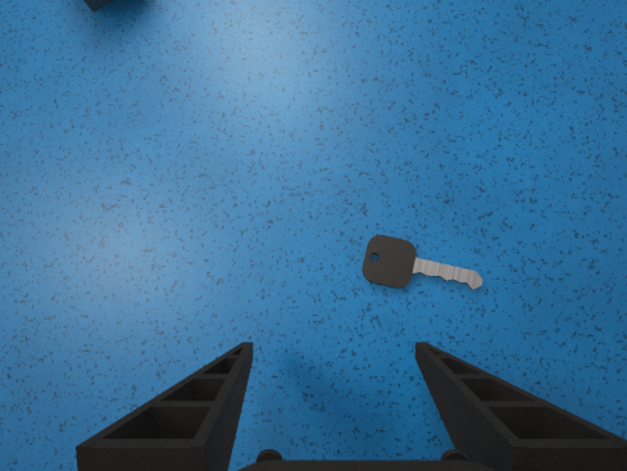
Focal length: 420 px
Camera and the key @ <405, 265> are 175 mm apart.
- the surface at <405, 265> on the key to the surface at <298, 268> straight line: 45 mm
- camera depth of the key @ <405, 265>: 175 mm
